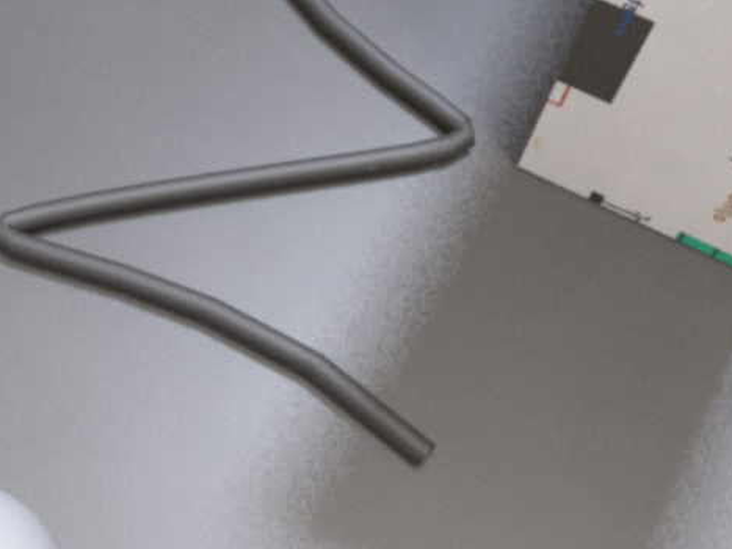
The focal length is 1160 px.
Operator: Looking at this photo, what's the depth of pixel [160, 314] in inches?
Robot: 9.5
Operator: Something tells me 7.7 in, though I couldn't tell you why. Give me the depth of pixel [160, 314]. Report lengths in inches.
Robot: 9.5
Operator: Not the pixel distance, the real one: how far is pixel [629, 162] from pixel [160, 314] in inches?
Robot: 4.1
